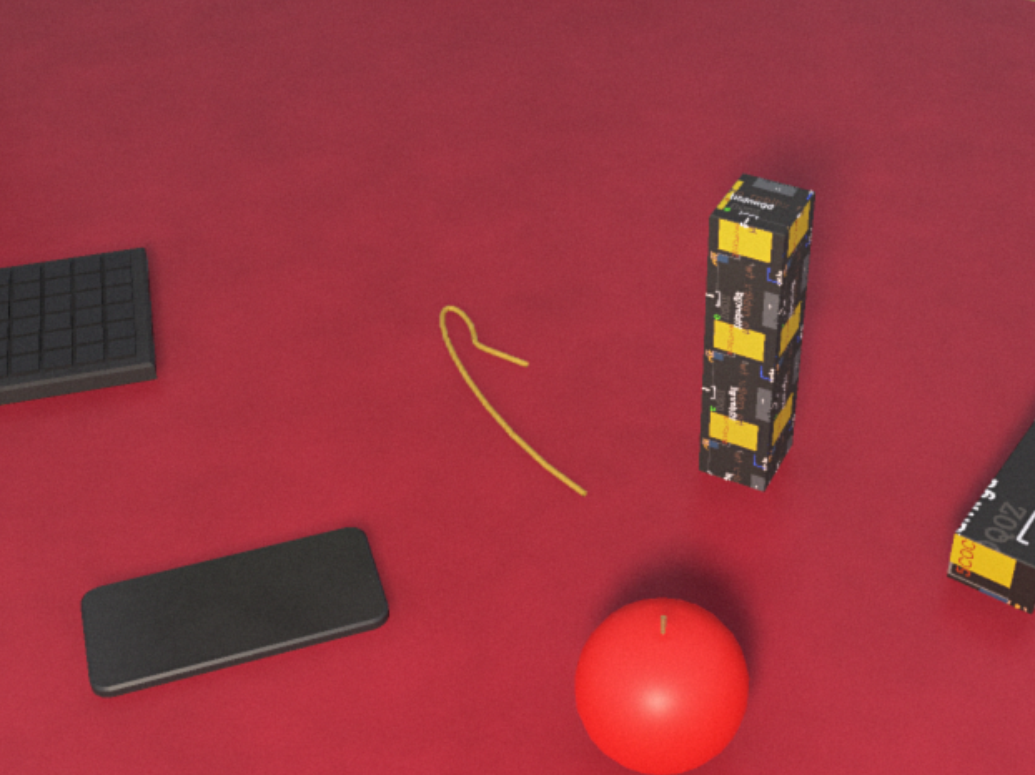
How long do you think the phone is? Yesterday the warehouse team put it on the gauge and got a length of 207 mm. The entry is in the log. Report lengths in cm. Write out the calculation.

True size ≈ 20.7 cm (your figure)
So the length is 20.7 cm.
